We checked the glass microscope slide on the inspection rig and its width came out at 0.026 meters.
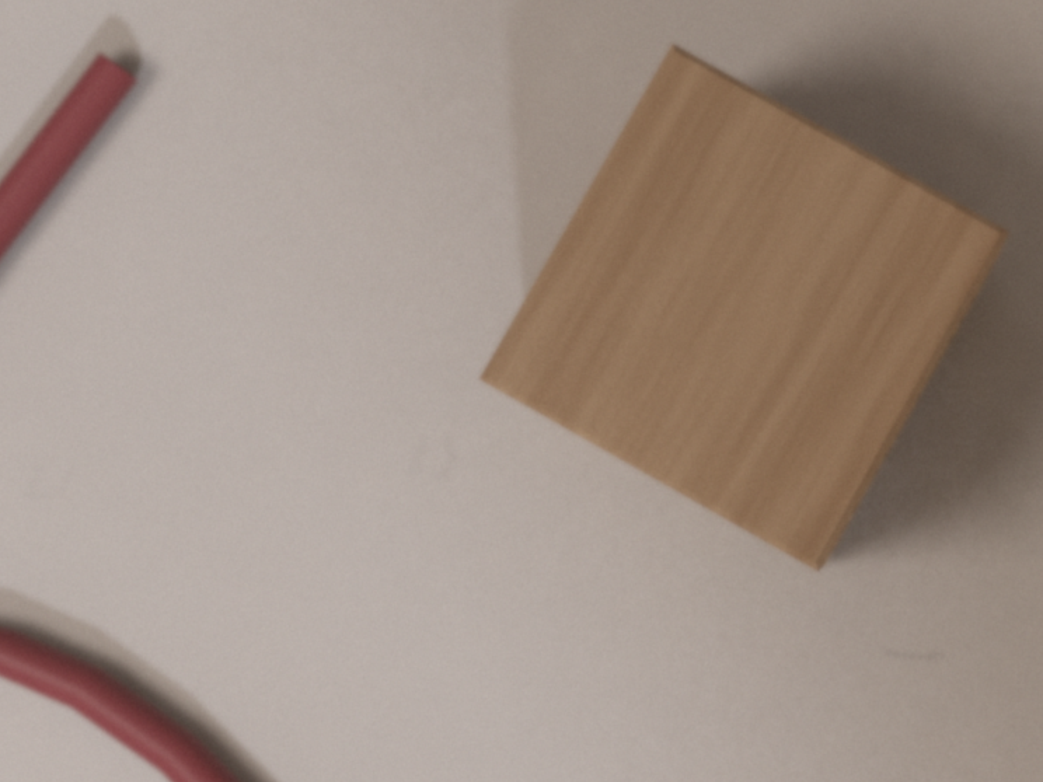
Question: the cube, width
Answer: 0.037 meters

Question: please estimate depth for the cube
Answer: 0.244 meters

